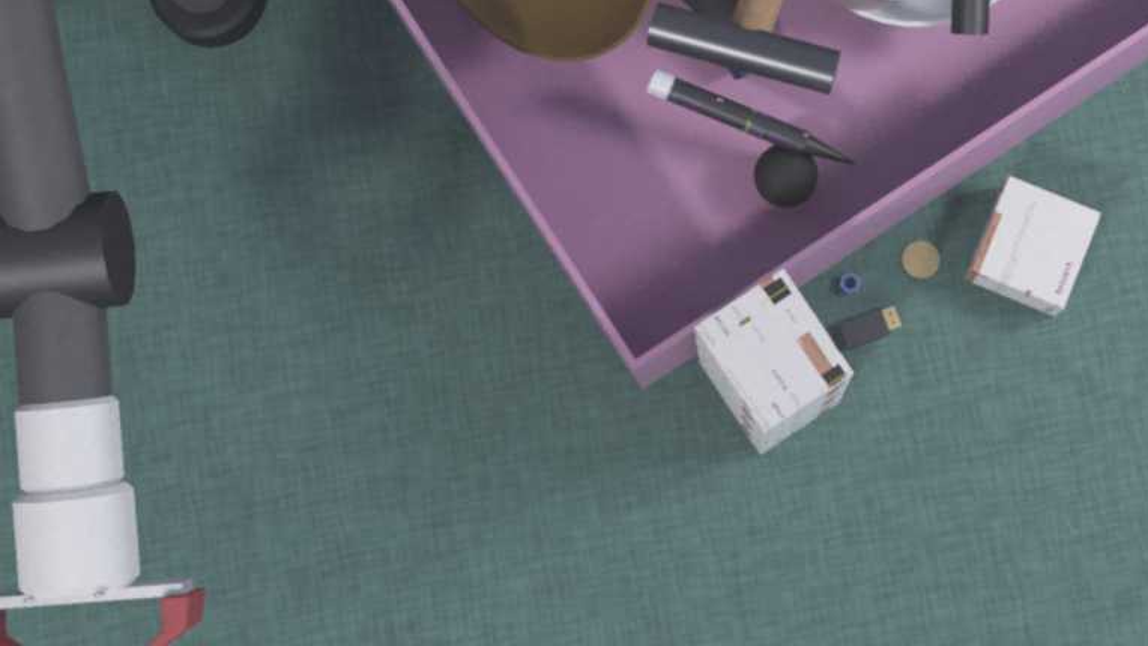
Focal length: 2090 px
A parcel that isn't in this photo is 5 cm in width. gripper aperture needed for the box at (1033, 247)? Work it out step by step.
Depth: about 136.1 cm
Opposite edges: (986, 228), (1080, 265)
Size in the image = sqrt((1080 - 986)^2 + (265 - 228)^2) = 101 px
True size = depth * size in the image / focal length = 136.1 * 101 / 2090 = 6.6 cm
